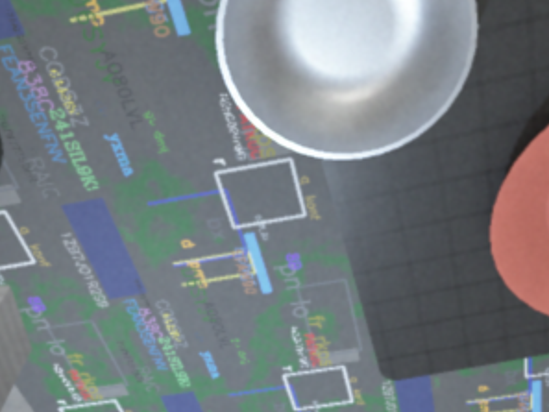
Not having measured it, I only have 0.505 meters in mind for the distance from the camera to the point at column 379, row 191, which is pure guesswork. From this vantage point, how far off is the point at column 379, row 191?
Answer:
0.423 meters
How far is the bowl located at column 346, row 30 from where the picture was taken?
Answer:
0.361 meters
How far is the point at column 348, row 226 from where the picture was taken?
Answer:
0.44 meters
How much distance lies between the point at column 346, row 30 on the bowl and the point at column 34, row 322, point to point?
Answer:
0.329 meters
